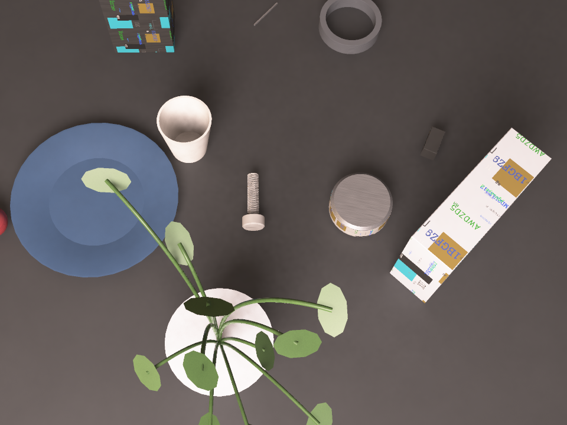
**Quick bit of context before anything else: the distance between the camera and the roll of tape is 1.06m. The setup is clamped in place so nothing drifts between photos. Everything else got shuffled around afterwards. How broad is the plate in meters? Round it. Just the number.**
0.21

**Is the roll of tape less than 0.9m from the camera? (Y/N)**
N.

